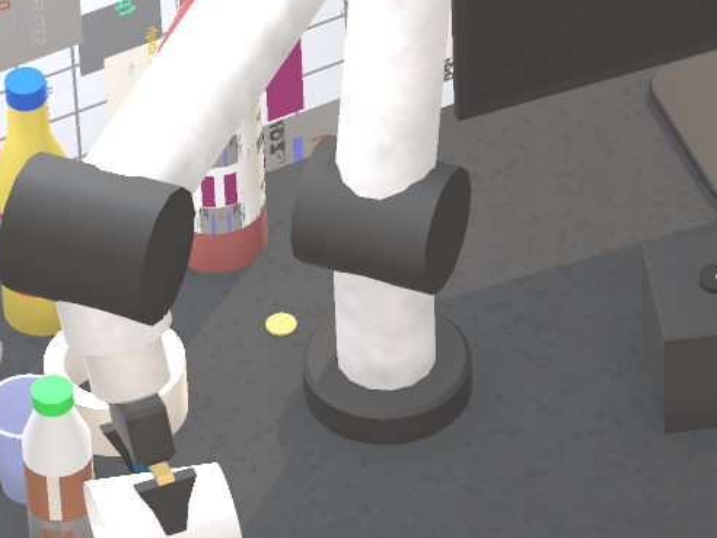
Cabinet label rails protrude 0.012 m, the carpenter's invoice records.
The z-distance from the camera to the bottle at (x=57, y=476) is 5.3 m.
